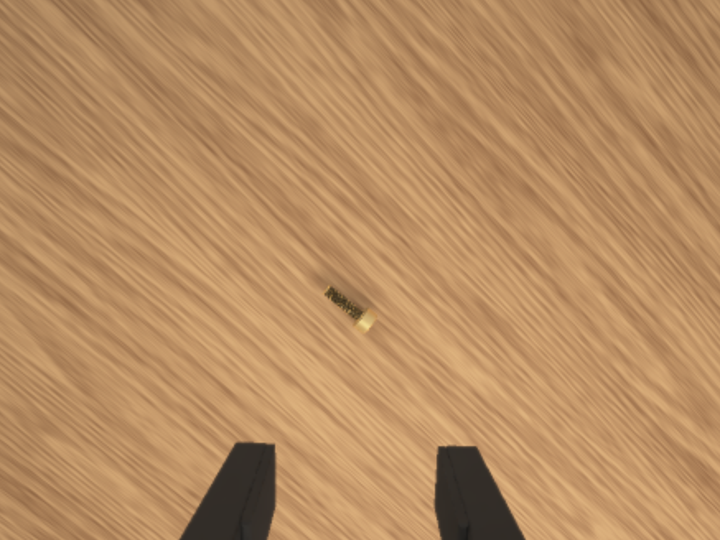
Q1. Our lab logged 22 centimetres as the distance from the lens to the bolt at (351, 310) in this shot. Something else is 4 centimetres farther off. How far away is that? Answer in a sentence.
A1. It works out to 26 centimetres.

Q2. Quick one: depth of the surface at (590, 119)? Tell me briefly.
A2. 21.9 centimetres from the camera.

